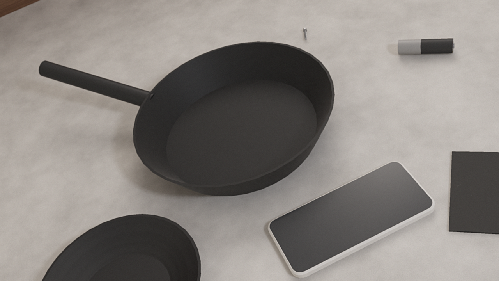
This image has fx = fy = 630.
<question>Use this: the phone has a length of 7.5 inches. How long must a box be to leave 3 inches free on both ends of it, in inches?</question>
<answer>13.5</answer>
